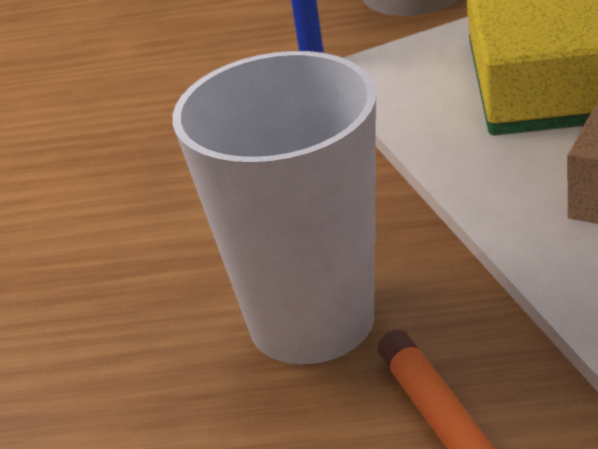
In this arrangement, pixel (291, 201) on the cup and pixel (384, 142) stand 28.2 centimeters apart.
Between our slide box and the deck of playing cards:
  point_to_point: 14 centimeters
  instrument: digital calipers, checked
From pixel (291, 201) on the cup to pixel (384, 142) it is 28.2 centimeters.
